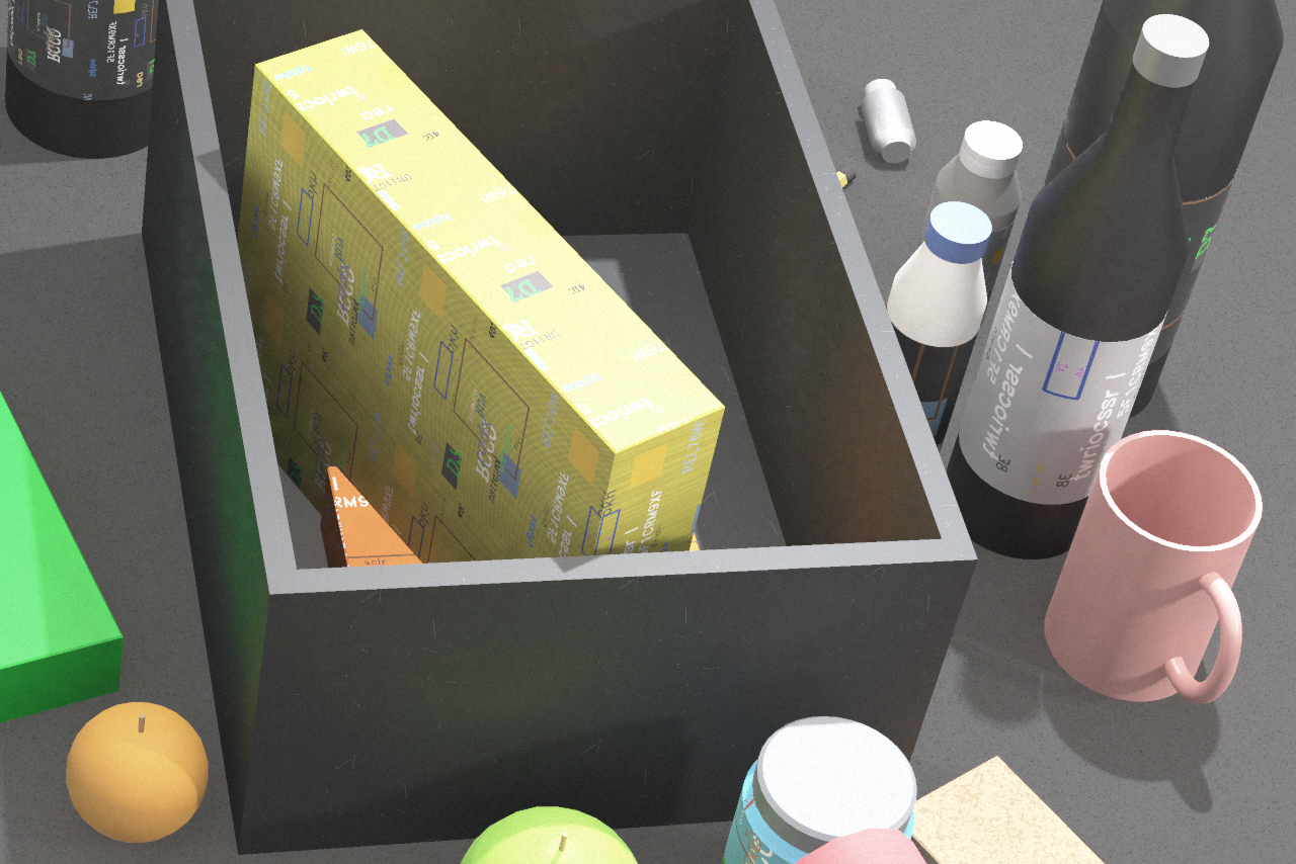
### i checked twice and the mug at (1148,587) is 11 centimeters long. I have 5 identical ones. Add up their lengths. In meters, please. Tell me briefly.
It works out to 0.55 m.

